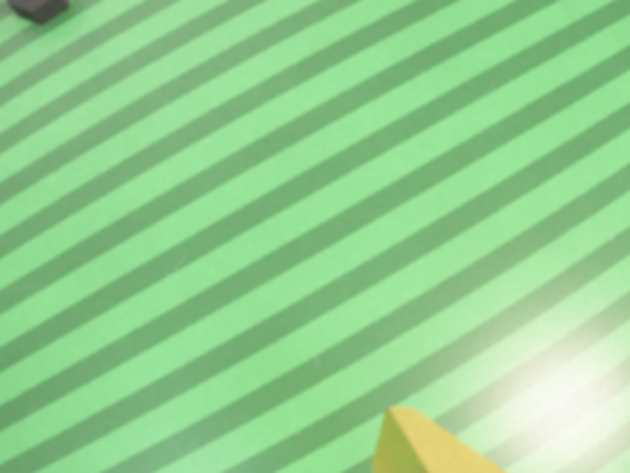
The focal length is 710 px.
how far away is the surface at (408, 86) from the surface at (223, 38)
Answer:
4 inches or so.
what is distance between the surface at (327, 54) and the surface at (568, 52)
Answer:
I get 5.3 inches.
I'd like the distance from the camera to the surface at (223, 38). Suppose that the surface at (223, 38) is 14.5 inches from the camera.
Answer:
That's given as 14.5 inches.
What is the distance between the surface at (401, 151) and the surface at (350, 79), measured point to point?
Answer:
It comes to 1.8 inches.
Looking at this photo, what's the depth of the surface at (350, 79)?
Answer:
14.3 inches.
